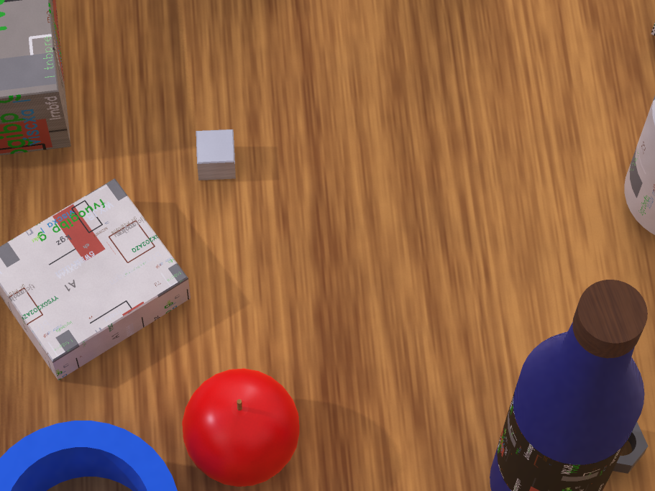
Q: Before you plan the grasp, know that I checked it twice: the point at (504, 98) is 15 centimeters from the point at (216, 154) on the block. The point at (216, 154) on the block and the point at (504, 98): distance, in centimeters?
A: 15
